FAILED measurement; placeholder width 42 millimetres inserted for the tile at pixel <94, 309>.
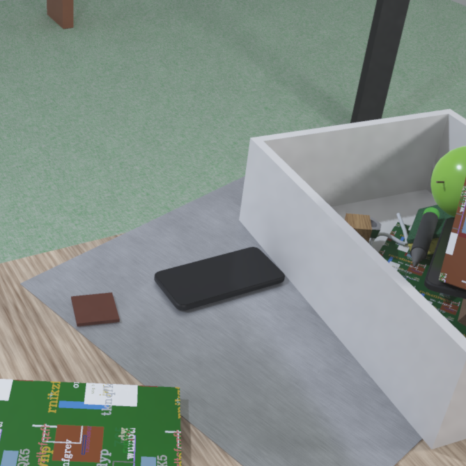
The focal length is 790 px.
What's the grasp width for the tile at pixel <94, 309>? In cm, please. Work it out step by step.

Depth ~ 86.2 cm
Opposite edges: (73, 311), (115, 307)
Apparent size = sqrt((115 - 73)**2 + (311 - 307)**2) = 42 px
Real size = depth * apparent size / focal length = 86.2 * 42 / 790 = 4.6 cm
